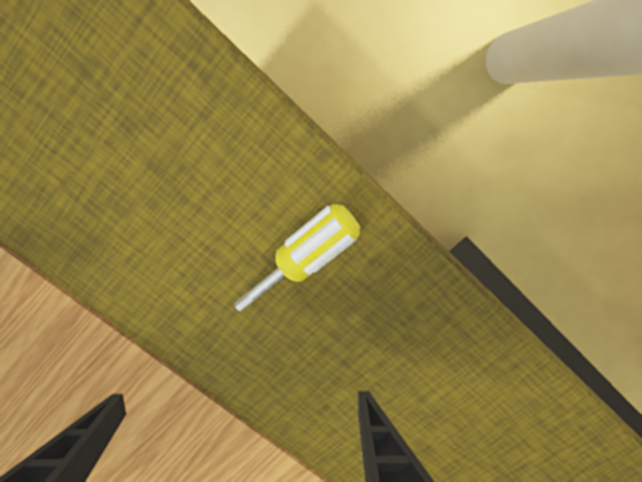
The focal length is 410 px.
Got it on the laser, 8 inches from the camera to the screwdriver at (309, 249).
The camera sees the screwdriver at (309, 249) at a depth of 8 inches.
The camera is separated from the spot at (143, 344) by 10 inches.
